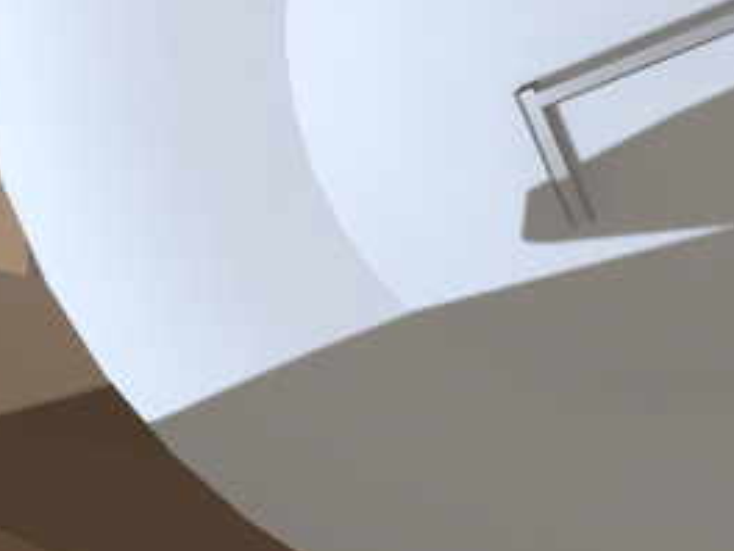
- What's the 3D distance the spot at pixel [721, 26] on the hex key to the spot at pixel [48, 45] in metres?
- 0.118 m
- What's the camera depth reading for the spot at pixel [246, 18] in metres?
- 0.183 m
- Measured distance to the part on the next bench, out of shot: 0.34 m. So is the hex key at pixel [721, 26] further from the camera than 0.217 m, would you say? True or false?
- false
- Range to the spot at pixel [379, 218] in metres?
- 0.199 m
